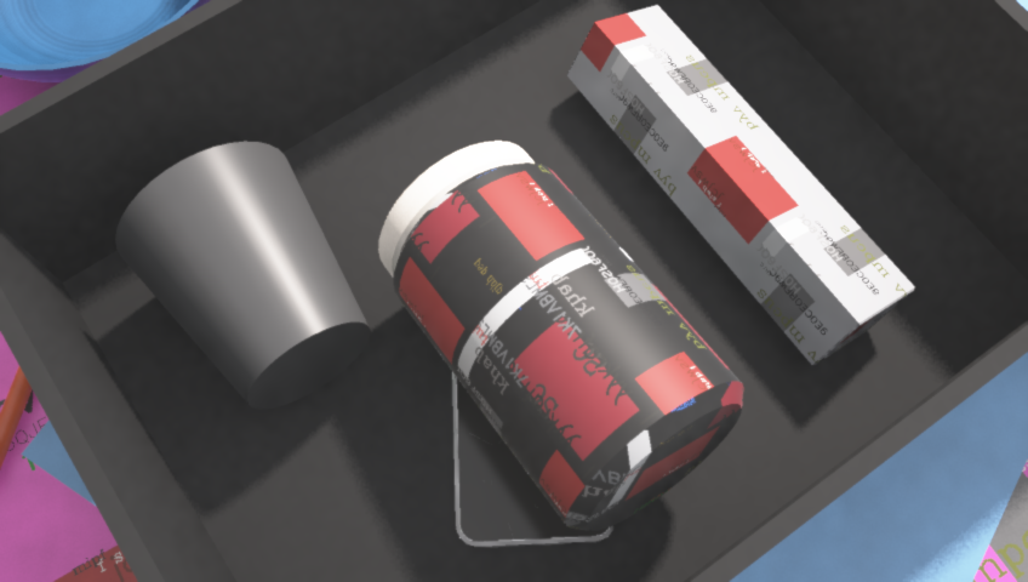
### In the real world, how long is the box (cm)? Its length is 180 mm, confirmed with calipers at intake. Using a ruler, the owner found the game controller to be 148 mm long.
18 cm

